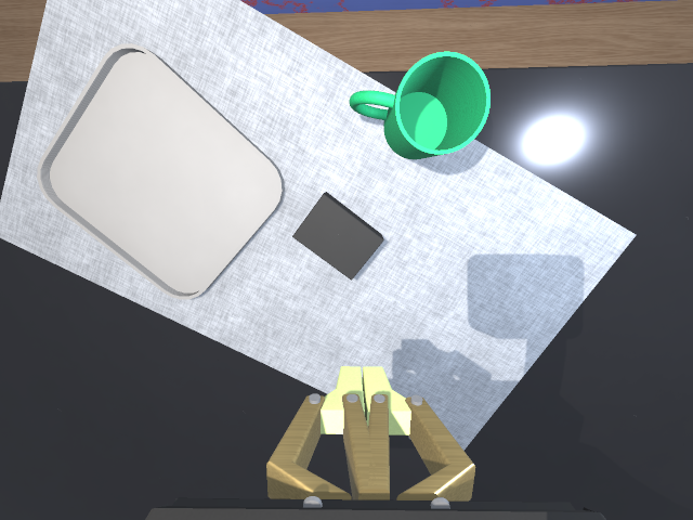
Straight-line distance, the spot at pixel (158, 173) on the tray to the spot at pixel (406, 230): 29 cm.
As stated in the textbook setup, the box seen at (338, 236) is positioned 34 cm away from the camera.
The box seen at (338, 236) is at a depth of 34 cm.
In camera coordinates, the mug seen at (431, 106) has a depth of 33.2 cm.
